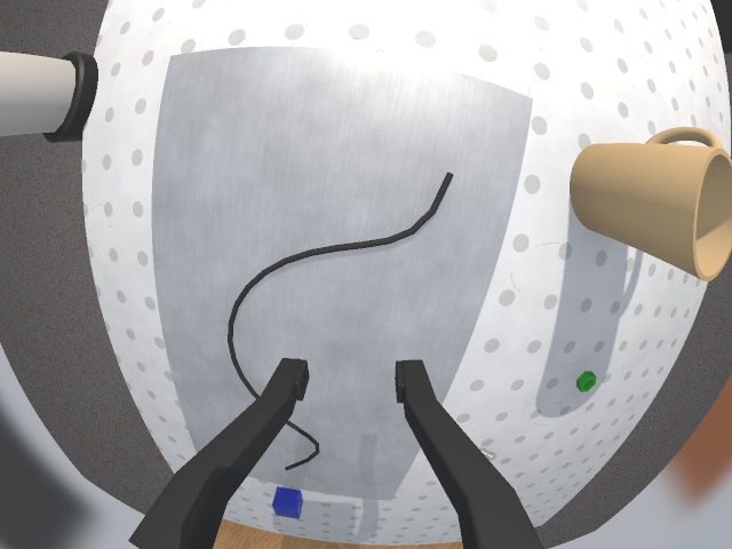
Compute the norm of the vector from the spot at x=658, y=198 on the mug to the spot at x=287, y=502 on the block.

Roughly 443 millimeters in a straight line.

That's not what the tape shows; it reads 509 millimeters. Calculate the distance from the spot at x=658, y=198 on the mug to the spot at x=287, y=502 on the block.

You said it's 509 millimeters.

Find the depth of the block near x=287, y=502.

It's 318 millimeters away.

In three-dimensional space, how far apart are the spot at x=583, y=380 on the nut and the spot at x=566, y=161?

I get 234 millimeters.

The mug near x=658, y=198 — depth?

Depth: 101 millimeters.

